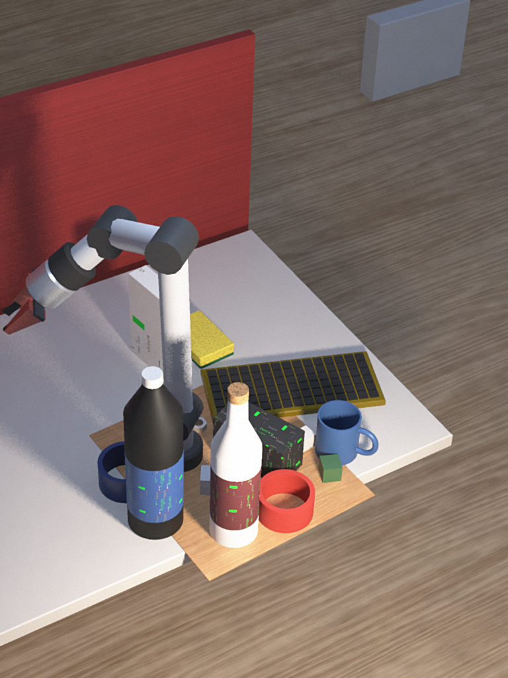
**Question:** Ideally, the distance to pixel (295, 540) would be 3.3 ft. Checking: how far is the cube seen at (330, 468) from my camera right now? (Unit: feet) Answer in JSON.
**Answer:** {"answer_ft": 7.4}

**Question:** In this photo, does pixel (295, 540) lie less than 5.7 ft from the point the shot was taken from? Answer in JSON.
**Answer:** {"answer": false}

